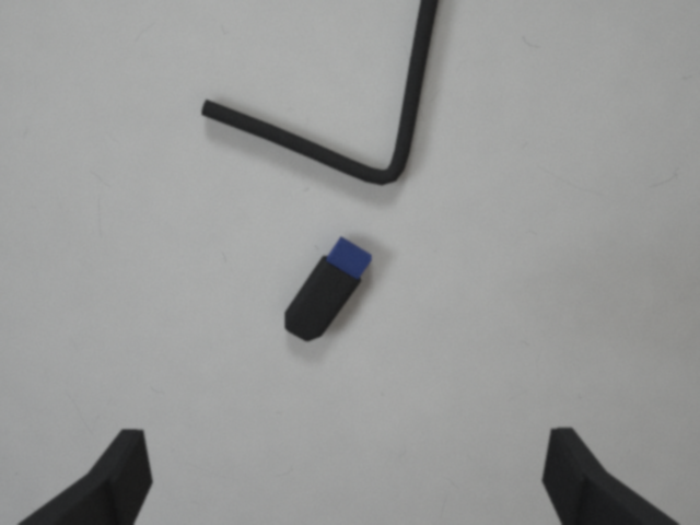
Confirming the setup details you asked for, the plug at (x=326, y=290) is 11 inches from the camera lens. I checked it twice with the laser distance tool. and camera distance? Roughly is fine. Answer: 11 inches
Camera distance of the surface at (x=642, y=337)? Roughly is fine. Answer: 12 inches
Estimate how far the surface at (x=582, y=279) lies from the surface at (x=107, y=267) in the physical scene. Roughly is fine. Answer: 10 inches
